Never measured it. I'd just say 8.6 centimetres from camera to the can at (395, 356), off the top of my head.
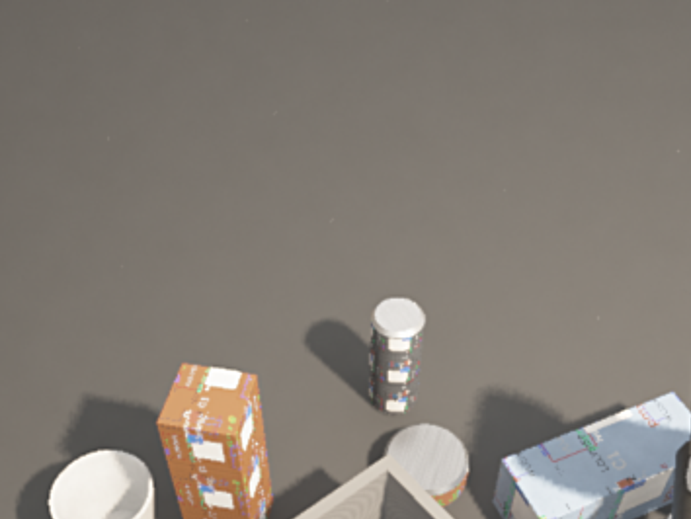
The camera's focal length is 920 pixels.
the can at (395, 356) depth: 90.5 centimetres
